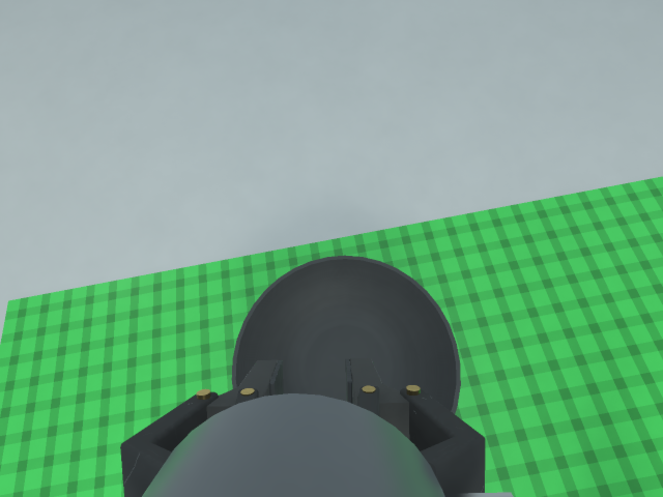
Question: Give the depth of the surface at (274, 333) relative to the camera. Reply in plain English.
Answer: The surface at (274, 333) is at a depth of 294 mm.

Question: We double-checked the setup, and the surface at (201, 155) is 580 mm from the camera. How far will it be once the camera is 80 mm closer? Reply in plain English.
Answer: Going by the figure you gave, it's 500 mm.

